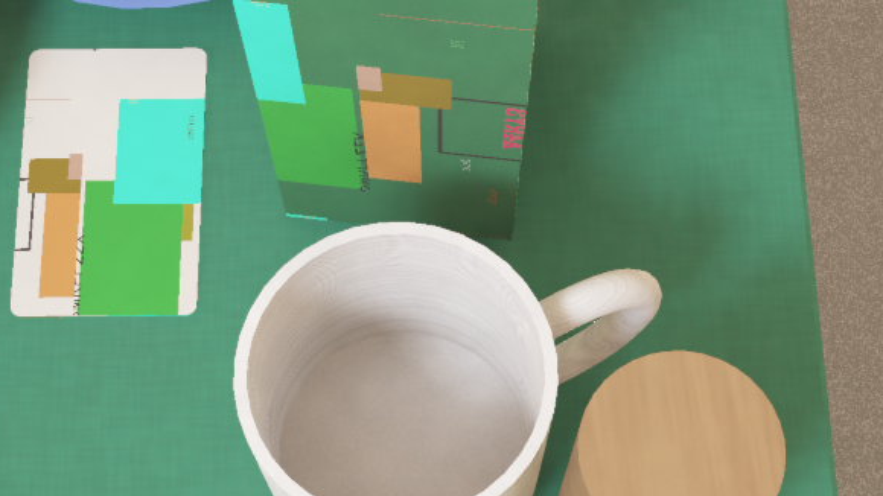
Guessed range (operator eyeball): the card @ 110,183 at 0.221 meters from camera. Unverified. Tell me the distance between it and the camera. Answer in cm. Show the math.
Actual span ≈ 5.4 cm
Opposite edges: (20, 179), (201, 186)
Apparent span = √((201 - 20)² + (186 - 179)²) = 181 px
Focal length ≈ 1590 px
Depth = focal length × actual span / apparent span = 1590 × 5.4 / 181 = 47.4 cm
